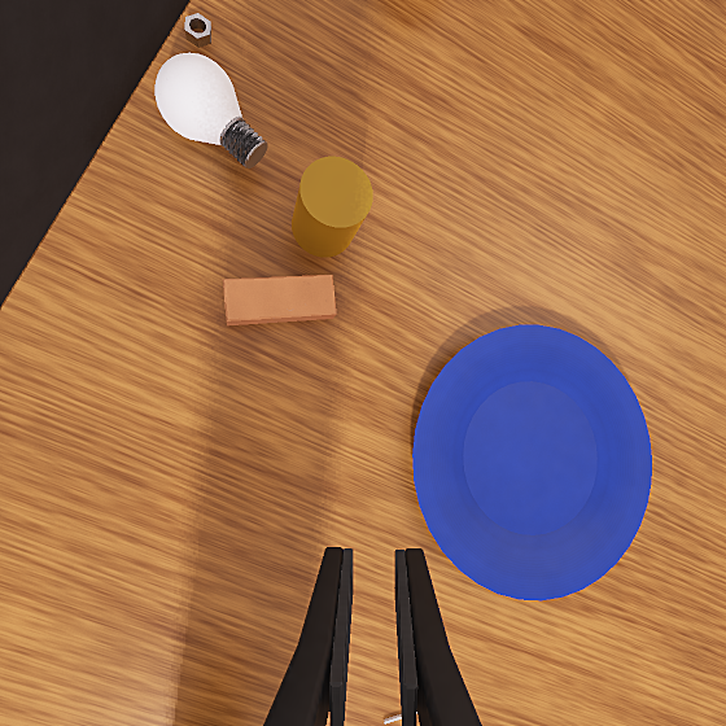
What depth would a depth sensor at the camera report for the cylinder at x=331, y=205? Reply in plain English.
Close to 13 in.

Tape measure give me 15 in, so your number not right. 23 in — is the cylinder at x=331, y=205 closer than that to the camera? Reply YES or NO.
YES

